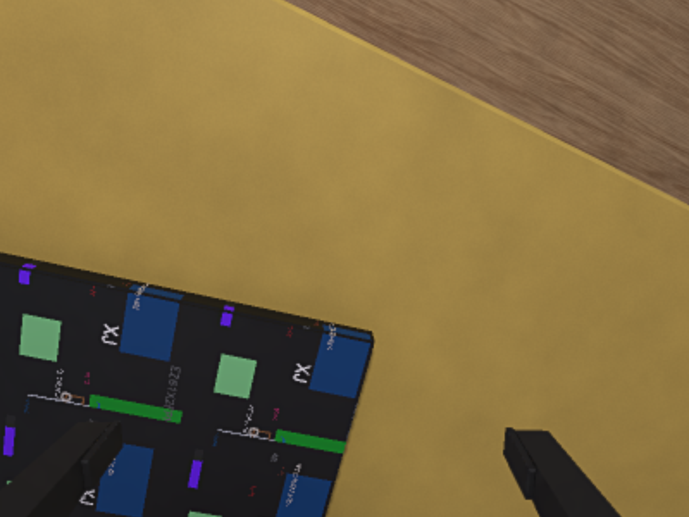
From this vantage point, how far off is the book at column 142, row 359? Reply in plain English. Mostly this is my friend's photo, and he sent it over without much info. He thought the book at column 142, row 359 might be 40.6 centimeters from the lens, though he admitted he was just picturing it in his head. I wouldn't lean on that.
The book at column 142, row 359 is at a depth of 21.2 centimeters.
